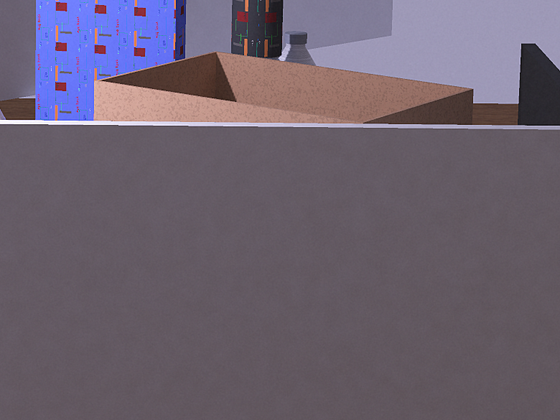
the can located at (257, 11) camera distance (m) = 3.55
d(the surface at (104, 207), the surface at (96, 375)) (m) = 0.19
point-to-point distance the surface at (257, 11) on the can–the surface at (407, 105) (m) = 0.26
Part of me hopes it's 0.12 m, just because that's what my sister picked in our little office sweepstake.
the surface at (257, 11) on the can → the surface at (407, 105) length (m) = 0.26
